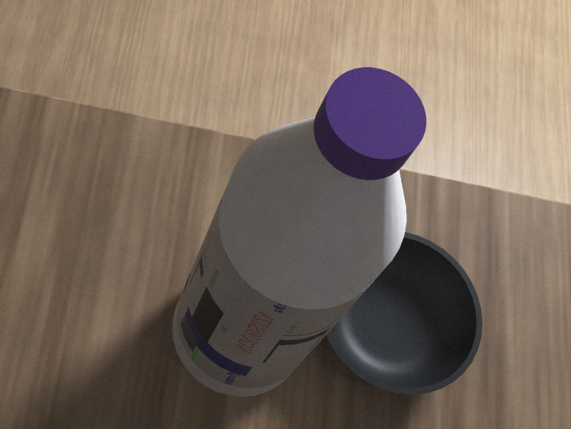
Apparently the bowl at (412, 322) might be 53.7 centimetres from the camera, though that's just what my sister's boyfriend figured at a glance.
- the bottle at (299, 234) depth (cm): 30.5
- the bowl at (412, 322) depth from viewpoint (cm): 47.1
